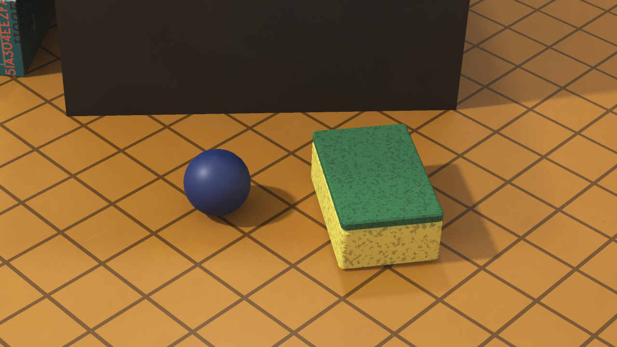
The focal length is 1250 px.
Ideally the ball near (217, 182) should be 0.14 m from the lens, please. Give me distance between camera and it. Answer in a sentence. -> The z-distance from the camera to the ball near (217, 182) is 0.721 m.
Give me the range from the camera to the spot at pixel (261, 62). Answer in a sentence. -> Relative to the camera, the spot at pixel (261, 62) sits at a depth of 0.811 m.
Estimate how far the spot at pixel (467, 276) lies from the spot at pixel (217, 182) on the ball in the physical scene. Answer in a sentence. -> The Euclidean distance from the spot at pixel (217, 182) on the ball to the spot at pixel (467, 276) measures 0.153 m.
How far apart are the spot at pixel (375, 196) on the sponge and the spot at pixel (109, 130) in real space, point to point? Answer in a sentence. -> Measured in 3D, the distance from the spot at pixel (375, 196) on the sponge to the spot at pixel (109, 130) is 0.201 m.
